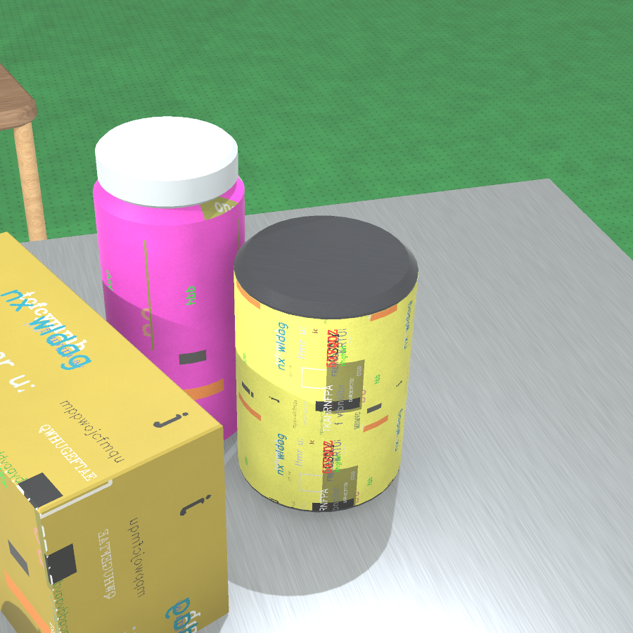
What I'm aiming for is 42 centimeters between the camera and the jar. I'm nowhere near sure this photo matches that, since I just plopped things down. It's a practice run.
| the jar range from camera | 42.2 centimeters |
